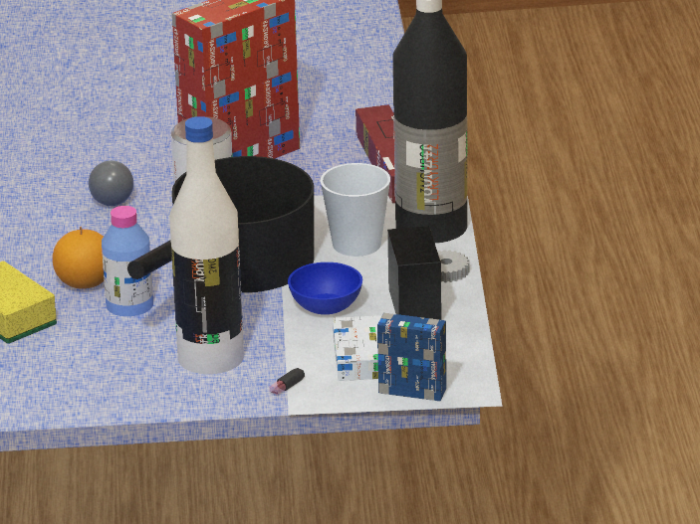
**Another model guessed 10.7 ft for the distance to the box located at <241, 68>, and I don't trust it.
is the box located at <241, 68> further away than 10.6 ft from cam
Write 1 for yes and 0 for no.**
1

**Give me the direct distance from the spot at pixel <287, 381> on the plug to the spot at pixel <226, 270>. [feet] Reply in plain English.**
In the real scene, the spot at pixel <287, 381> on the plug and the spot at pixel <226, 270> are separated by 0.5 ft, point to point.

